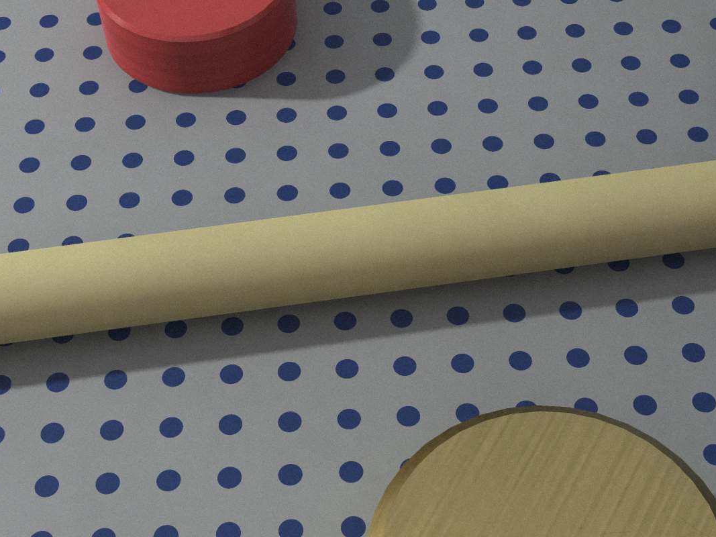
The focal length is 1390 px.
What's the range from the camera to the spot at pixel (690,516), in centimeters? 31.3 centimeters.
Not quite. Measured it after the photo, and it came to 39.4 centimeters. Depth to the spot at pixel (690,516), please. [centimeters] 39.4 centimeters.
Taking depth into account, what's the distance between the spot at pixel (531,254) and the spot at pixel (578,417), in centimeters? 8.2 centimeters
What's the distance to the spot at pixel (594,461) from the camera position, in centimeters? The depth is 40.5 centimeters.
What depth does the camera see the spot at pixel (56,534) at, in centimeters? The camera is 44.4 centimeters from the spot at pixel (56,534).
